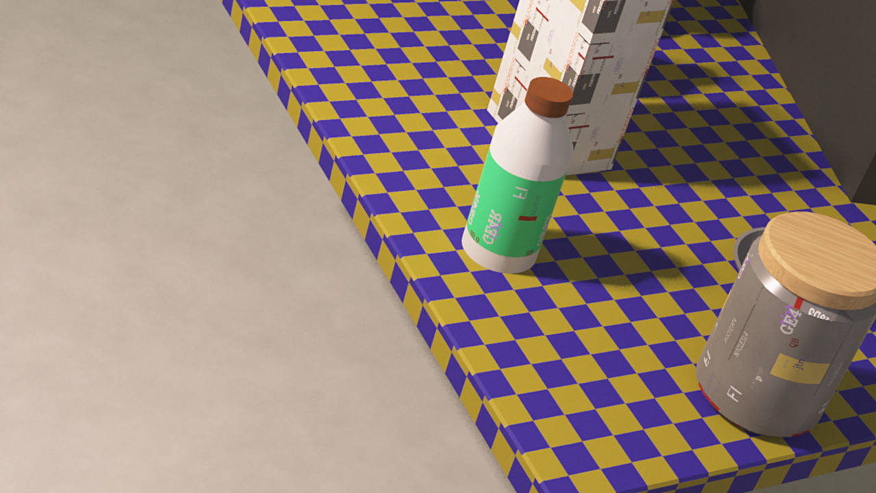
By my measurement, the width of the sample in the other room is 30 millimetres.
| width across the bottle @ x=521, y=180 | 54 millimetres. |
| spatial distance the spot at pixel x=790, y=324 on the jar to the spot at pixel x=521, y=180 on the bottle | 205 millimetres. |
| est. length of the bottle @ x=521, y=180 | 145 millimetres. |
